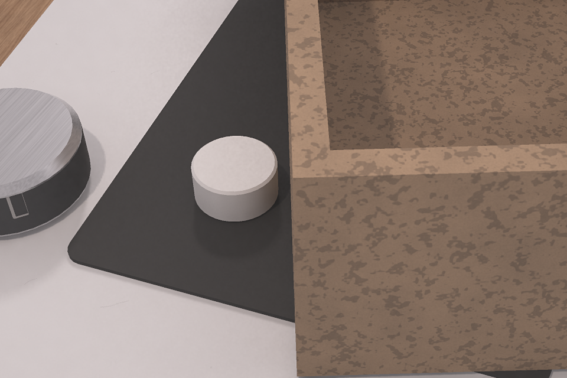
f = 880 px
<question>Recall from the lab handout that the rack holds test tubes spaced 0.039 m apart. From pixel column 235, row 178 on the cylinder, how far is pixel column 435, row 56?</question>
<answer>0.171 m</answer>
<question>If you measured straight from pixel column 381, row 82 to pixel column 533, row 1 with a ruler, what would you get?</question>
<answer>0.135 m</answer>
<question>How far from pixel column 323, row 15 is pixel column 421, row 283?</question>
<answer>0.279 m</answer>
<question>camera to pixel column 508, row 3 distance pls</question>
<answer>0.578 m</answer>
